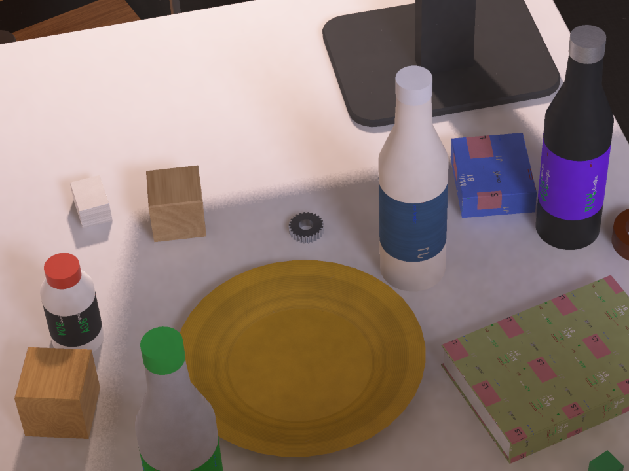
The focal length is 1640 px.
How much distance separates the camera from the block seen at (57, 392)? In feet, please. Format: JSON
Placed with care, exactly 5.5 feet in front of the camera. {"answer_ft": 5.5}
